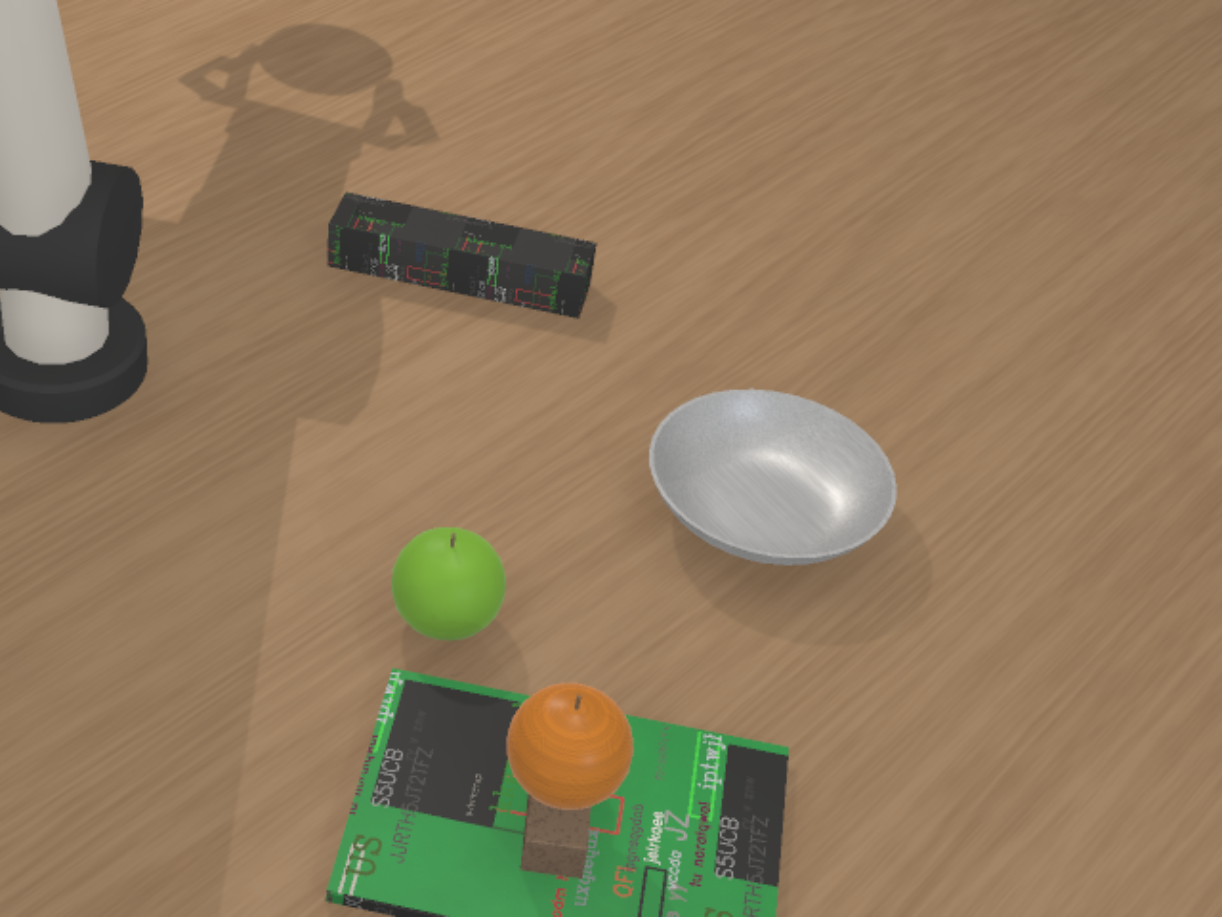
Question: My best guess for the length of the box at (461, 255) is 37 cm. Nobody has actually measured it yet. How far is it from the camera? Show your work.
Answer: True span ≈ 20.4 cm
Endpoints: (328, 226), (588, 280)
Span in pixels = sqrt((588 - 328)^2 + (280 - 226)^2) = 266 px
Focal length ≈ 1850 px
Distance from the camera = focal length * true span / span in pixels = 1850 * 20.4 / 266 = 141.9 cm
